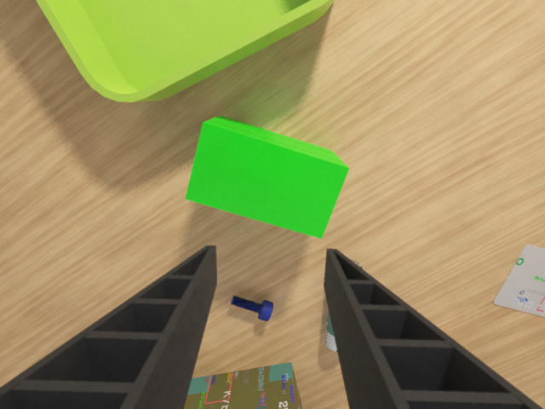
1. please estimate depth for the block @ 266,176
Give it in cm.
17.4 cm, roughly.
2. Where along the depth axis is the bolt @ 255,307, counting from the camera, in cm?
25.4 cm or so.
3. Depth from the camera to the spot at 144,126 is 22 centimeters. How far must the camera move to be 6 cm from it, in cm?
That would be 16 cm.
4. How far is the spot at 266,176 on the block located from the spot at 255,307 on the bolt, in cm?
Straight line: 12.4 cm.
